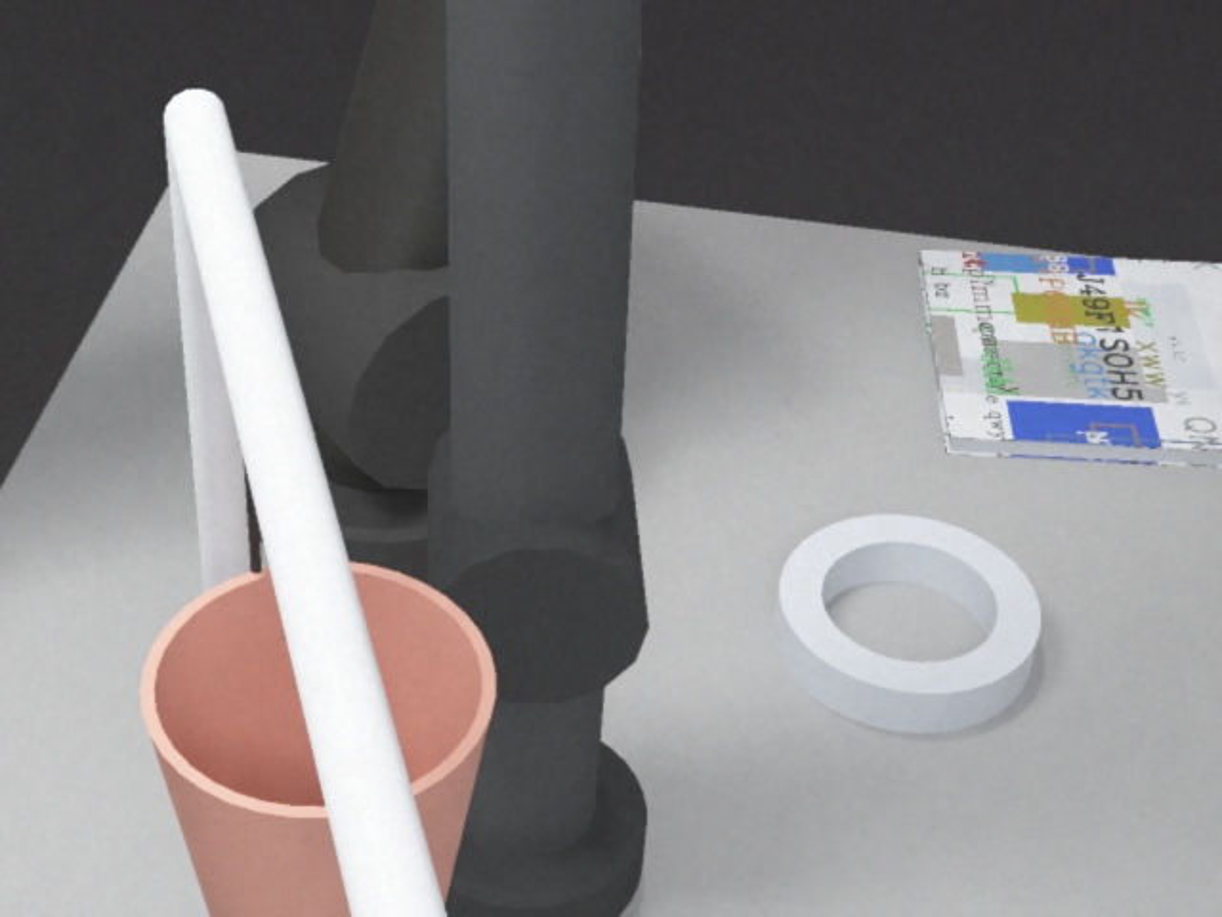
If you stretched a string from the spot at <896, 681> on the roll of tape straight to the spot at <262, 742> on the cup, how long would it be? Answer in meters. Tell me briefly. My estimate is 0.46 meters.
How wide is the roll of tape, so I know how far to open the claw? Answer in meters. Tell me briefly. About 0.109 meters.
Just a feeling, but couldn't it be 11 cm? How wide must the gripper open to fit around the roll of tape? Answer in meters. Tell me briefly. Roughly 0.109 meters.
